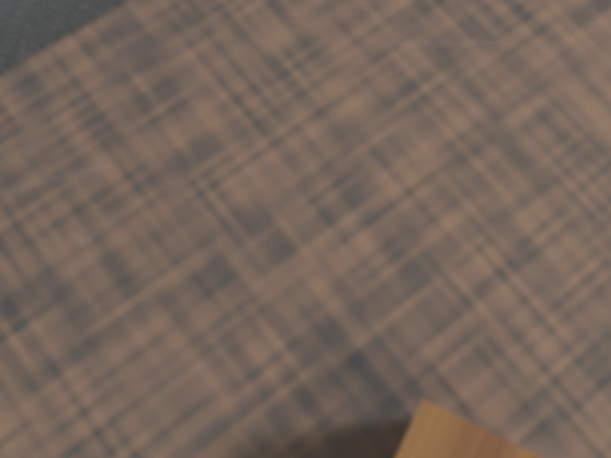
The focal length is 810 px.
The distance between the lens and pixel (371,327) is 236 mm.
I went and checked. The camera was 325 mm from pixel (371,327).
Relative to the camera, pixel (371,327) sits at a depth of 325 mm.
